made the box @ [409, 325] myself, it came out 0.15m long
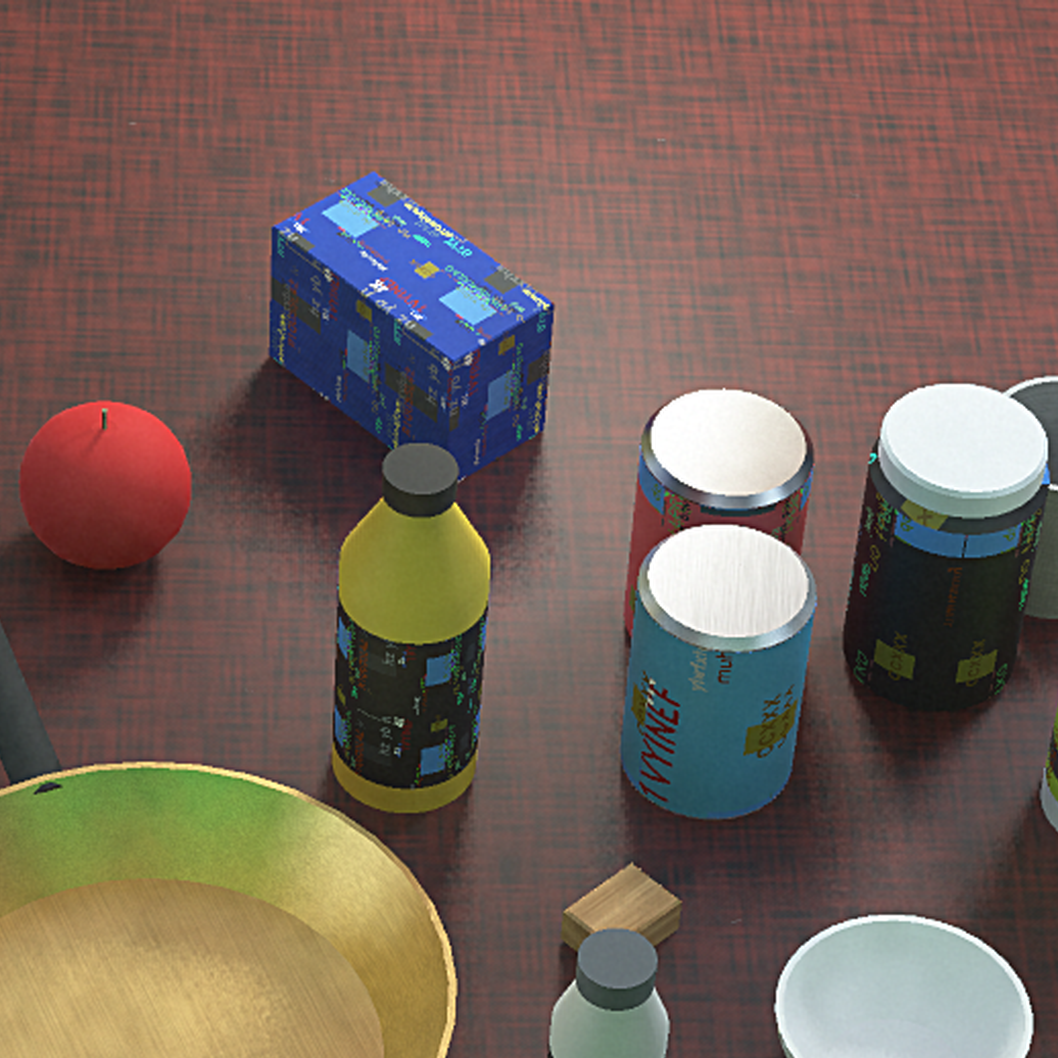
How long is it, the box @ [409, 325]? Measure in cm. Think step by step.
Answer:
Real size ≈ 15.0 cm (as stated)
There's nothing to calculate: the length is 15.0 cm.
